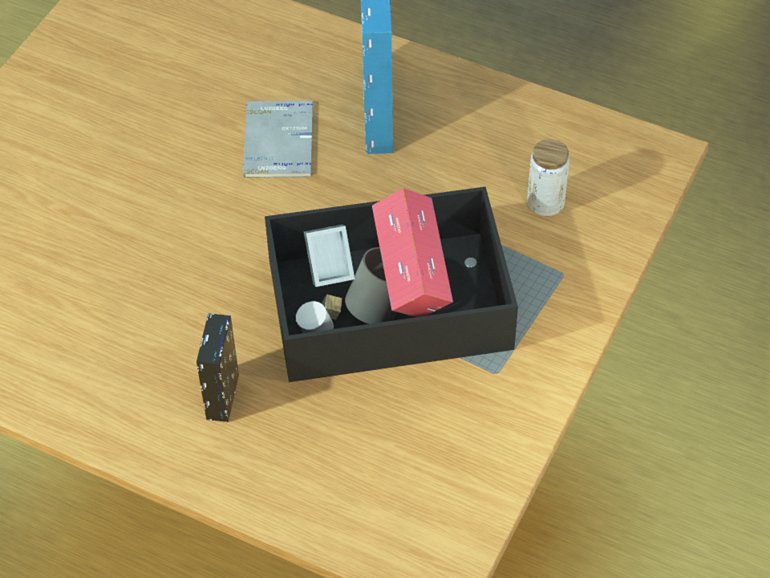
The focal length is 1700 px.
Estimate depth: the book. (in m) 3.12
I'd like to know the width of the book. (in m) 0.12
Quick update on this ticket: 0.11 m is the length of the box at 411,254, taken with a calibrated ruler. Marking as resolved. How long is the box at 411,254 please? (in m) 0.11
